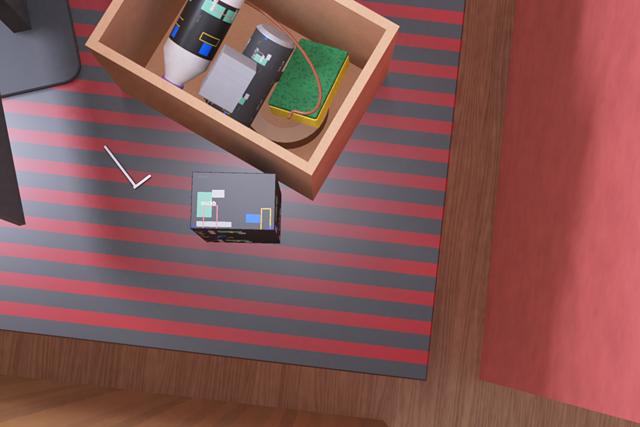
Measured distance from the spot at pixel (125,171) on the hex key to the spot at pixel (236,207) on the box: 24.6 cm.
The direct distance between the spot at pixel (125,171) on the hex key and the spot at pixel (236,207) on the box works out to 24.6 cm.
